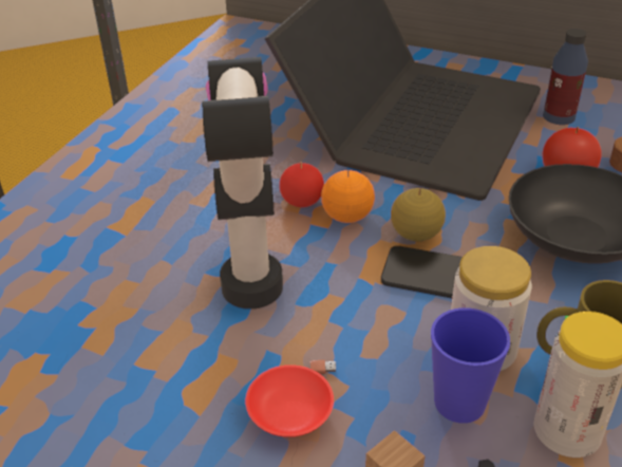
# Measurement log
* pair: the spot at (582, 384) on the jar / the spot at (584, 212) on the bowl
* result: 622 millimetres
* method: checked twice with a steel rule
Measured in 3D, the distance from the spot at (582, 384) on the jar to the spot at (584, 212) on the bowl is 622 millimetres.
